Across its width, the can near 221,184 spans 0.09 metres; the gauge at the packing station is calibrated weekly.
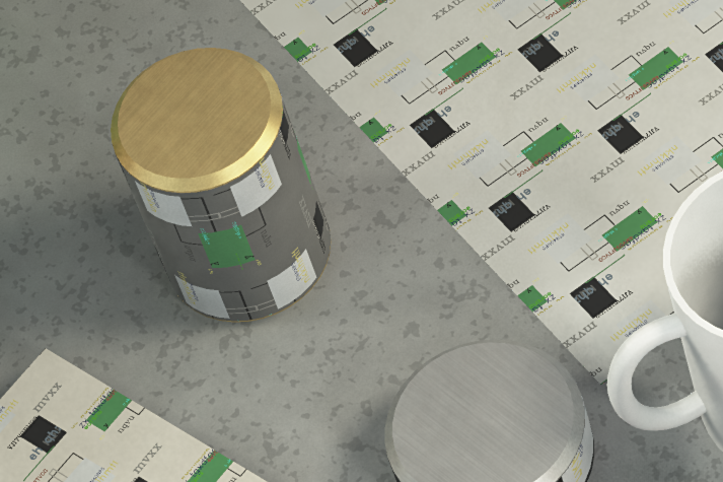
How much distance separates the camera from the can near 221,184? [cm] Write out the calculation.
Actual span: about 9.0 cm, as given
Edges: (141, 214), (302, 155)
Span in the image = sqrt((302 - 141)^2 + (214 - 155)^2) = 171 px
Focal length: about 4480 px
Depth = focal length * actual span / span in the image = 4480 * 9.0 / 171 = 235.8 cm
